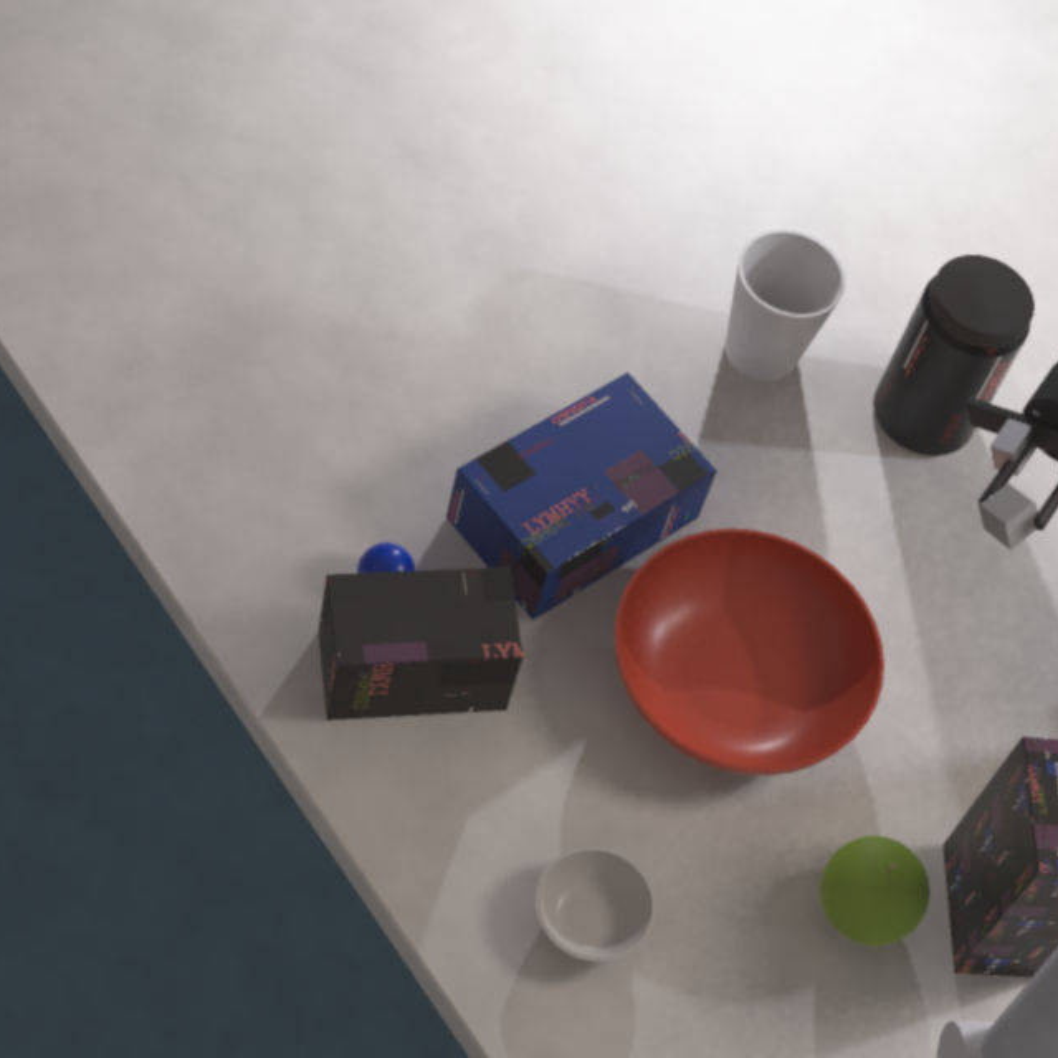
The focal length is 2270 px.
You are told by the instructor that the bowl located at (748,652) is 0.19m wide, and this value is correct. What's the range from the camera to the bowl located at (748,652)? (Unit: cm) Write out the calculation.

Physical size = 19.0 cm (given)
Edges: (615, 652), (881, 652)
Size in the image = 881 - 615 = 266 px
Depth = focal length * physical size / size in the image = 2270 * 19.0 / 266 = 162.1 cm
